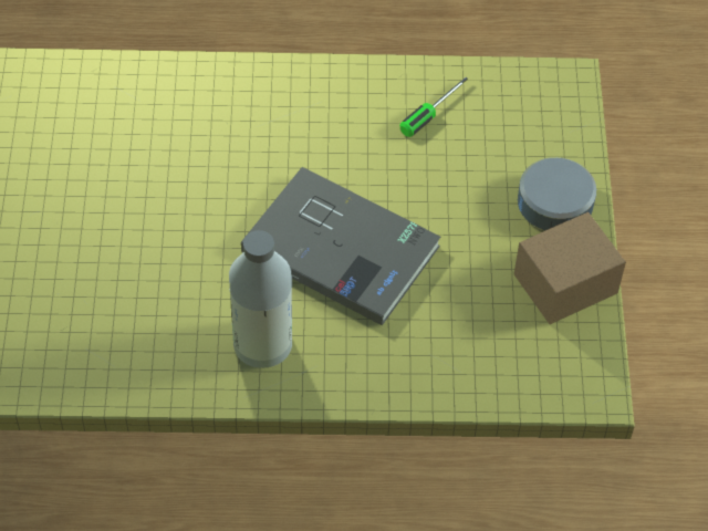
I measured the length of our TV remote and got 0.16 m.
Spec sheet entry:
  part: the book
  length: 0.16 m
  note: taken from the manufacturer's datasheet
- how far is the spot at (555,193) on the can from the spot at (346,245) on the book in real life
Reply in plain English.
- It comes to 0.21 m.
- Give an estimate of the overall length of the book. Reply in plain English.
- That's given as 0.16 m.
